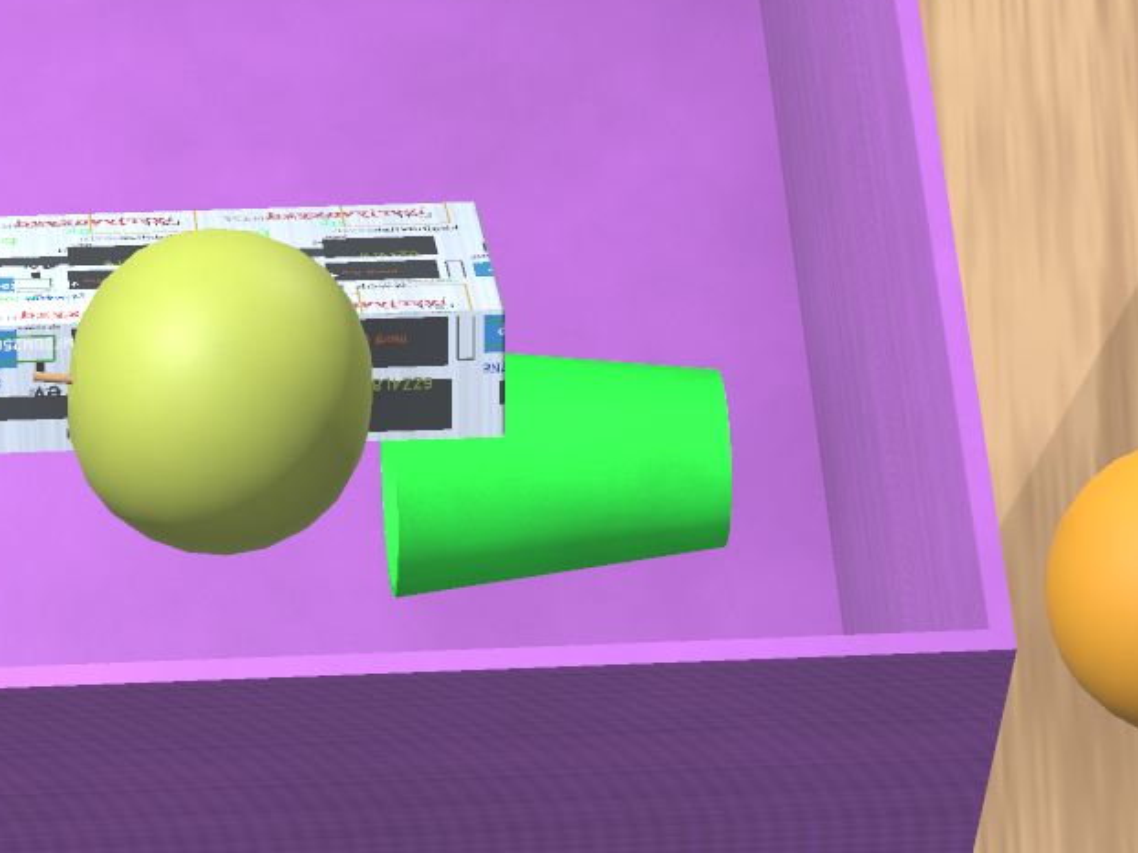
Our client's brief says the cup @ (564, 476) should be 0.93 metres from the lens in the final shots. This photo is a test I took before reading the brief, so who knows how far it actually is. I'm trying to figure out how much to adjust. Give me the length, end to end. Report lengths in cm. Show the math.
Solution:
Depth ≈ 164.5 cm
Edge pixels: (382, 486), (729, 433)
Span in the image = √((729 - 382)² + (486 - 433)²) = 351 px
Focal length ≈ 5980 px
Real span = depth × span in the image / focal length = 164.5 × 351 / 5980 = 9.7 cm
